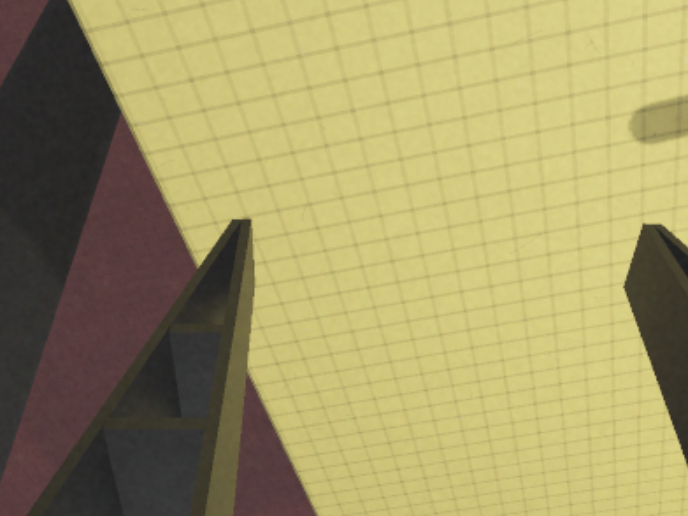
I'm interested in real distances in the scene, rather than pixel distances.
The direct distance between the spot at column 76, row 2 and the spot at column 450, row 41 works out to 11.1 centimetres.
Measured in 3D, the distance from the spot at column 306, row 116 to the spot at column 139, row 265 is 110.6 centimetres.
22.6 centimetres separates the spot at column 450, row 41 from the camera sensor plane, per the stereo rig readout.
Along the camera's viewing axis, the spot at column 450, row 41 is 22.6 centimetres out.
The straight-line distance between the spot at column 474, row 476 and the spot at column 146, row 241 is 89.8 centimetres.
